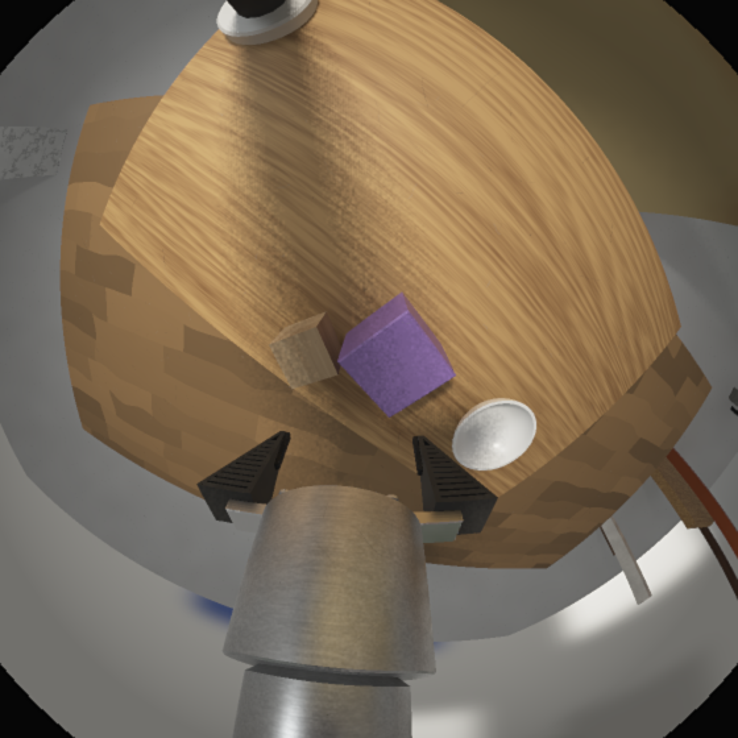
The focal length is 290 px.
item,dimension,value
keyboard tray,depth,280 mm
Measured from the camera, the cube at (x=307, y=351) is 214 mm away.
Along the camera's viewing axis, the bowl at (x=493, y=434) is 289 mm out.
